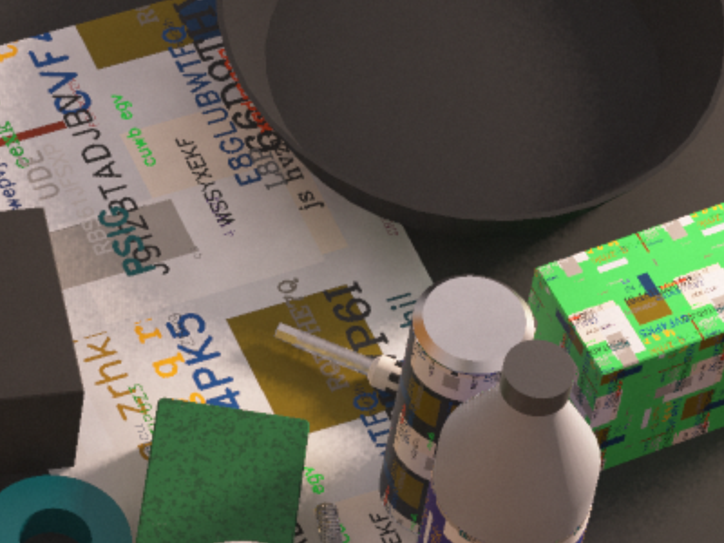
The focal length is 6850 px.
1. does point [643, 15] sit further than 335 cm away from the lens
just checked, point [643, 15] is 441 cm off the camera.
Yes.
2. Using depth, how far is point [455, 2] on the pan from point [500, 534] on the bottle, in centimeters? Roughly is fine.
~56 cm.
